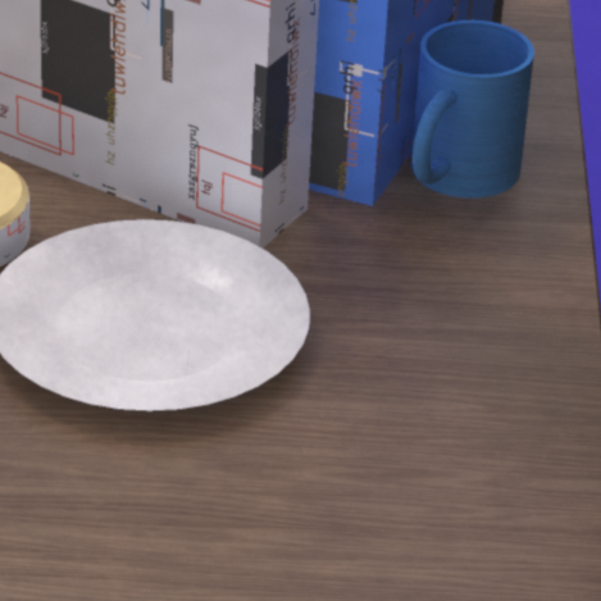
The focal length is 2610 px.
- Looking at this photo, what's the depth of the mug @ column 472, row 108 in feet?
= 4.9
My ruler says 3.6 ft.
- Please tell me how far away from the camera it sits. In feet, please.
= 3.6
